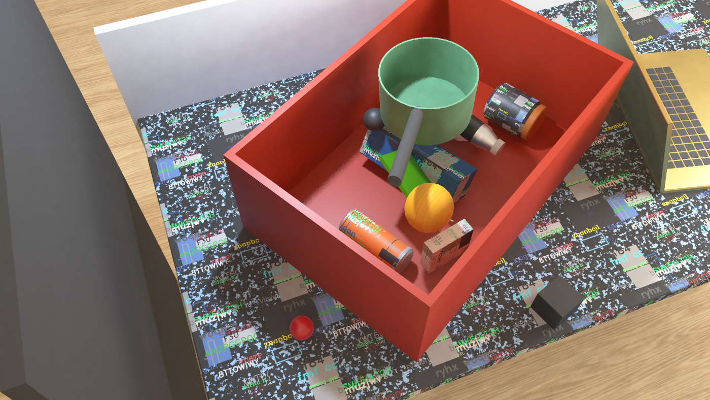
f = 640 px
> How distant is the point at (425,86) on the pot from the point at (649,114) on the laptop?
approximately 39.8 cm
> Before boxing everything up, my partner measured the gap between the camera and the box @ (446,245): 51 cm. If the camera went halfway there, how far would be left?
25.5 cm
